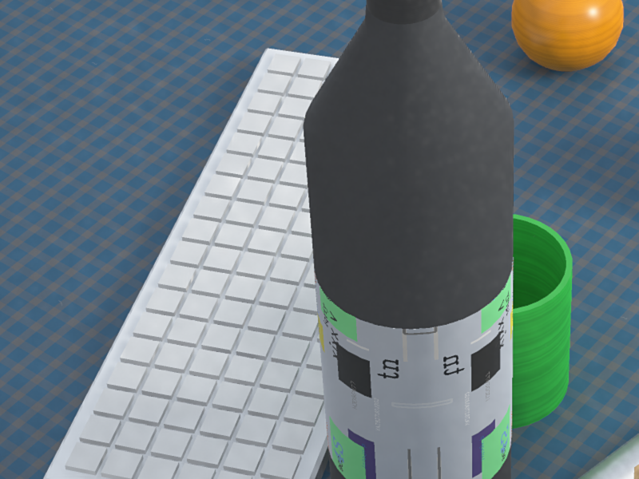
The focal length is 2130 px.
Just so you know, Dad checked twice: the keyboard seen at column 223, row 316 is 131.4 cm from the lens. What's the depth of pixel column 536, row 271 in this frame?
127.2 cm
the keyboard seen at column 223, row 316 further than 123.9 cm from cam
Yes
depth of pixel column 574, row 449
124.4 cm
